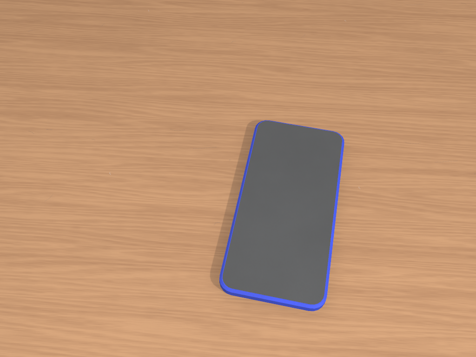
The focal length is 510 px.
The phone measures 0.069 m across.
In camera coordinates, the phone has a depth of 0.347 m.
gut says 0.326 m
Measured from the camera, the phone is 0.347 m away.
